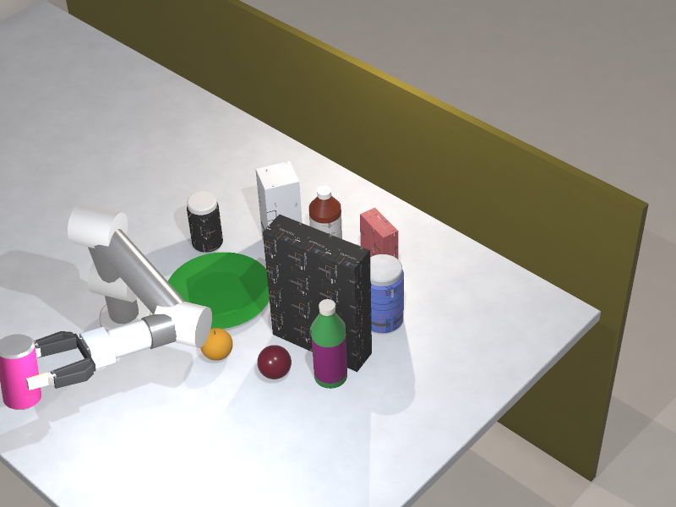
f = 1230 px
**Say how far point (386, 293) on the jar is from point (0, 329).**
0.8 m

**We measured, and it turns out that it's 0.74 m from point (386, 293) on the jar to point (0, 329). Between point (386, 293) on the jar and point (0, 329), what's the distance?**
0.74 m

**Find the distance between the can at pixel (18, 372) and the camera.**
1.93 m

